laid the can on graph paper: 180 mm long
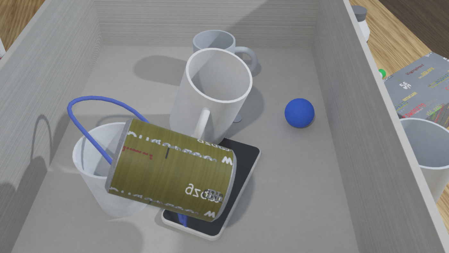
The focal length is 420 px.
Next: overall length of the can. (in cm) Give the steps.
True size = 18.0 cm (given)
There's nothing to calculate: the length is 18.0 cm.
